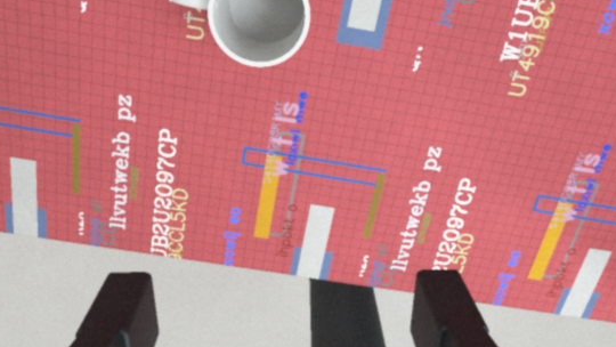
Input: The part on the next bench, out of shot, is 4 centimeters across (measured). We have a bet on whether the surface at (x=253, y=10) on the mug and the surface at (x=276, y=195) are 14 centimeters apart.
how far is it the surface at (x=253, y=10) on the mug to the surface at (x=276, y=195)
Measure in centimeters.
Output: 17.6
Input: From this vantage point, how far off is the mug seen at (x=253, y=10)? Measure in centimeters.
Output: 42.1
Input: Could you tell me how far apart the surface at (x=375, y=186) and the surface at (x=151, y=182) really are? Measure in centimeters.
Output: 21.8
